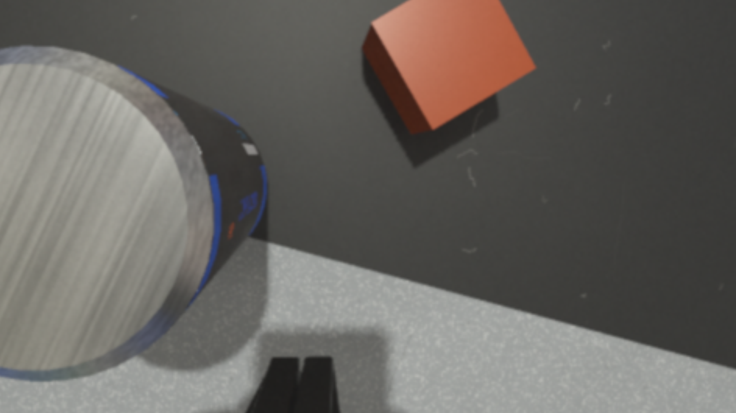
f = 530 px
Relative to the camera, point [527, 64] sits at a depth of 18.4 centimeters.
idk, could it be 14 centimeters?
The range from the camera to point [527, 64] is 18.4 centimeters.
